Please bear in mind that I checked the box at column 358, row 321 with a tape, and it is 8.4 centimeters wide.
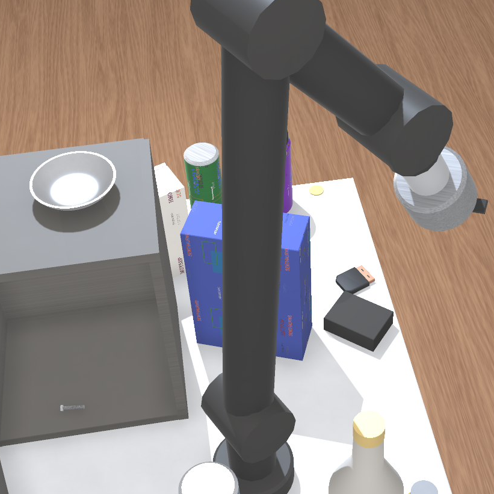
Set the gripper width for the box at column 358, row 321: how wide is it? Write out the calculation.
Real span = 8.4 cm (your figure)
There's nothing to calculate: the width is 8.4 cm.
